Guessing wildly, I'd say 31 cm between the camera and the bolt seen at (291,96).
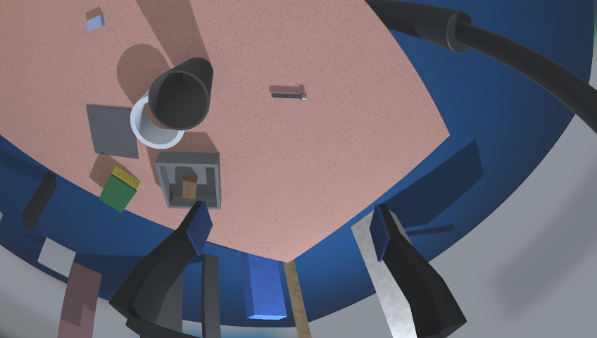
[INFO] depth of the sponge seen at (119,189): 36.9 cm
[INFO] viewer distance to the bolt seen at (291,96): 35.5 cm
